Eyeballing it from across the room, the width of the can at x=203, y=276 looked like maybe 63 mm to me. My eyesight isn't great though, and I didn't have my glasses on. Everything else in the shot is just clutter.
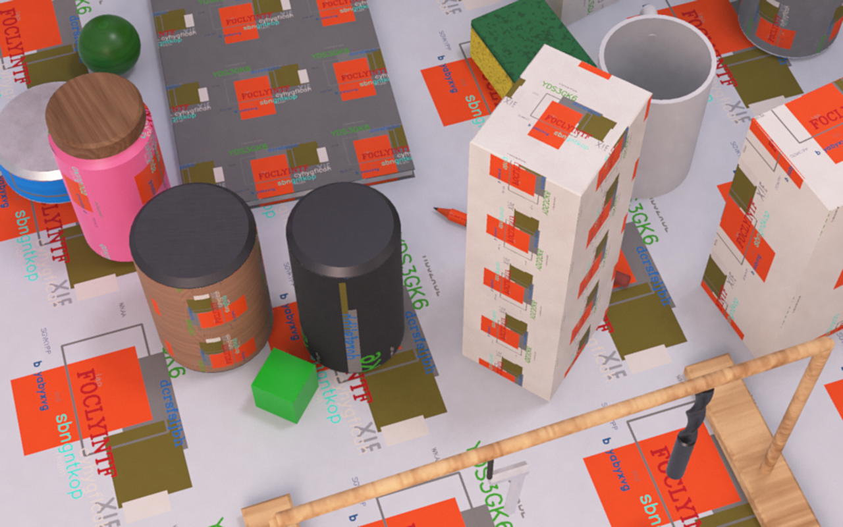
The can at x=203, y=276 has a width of 72 mm.
